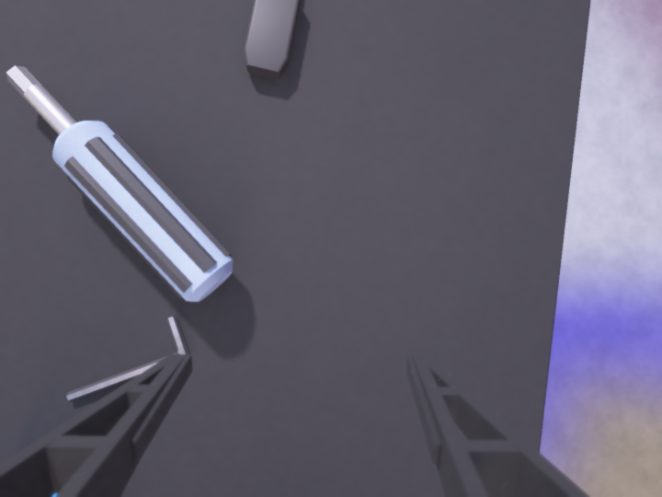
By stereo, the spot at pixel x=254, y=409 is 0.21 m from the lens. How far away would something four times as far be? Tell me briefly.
That would be 0.84 m.

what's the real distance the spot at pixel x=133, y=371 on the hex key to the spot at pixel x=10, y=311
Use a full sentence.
A string stretched from the spot at pixel x=133, y=371 on the hex key to the spot at pixel x=10, y=311 would measure 0.062 m.

